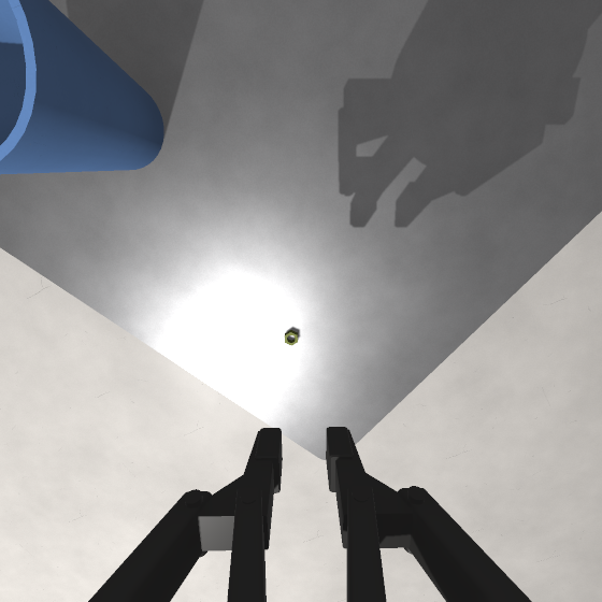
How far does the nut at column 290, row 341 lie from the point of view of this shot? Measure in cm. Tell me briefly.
Approximately 24 cm.
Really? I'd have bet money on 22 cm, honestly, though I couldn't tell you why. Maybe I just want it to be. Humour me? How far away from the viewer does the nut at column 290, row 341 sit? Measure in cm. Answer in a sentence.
It's about 24 cm away.
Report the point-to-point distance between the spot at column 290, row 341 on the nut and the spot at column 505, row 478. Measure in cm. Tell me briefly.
23 cm or so.
